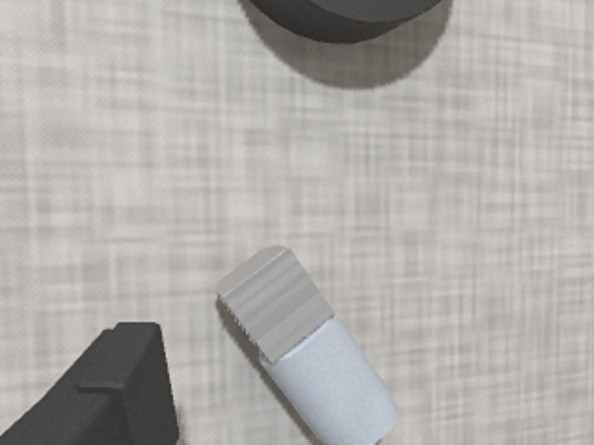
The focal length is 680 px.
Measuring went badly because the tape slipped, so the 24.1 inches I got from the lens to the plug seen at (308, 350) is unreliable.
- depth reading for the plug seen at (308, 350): 5.4 inches
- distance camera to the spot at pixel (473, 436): 6.7 inches
